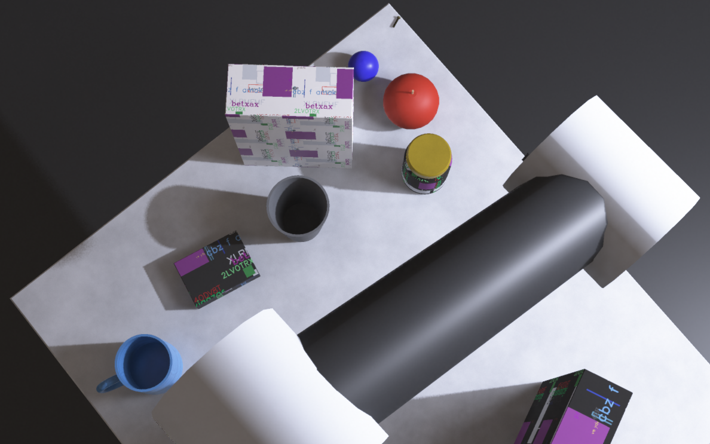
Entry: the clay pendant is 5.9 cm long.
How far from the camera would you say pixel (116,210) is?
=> About 222.8 cm.
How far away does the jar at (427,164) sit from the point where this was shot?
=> About 137.5 cm.
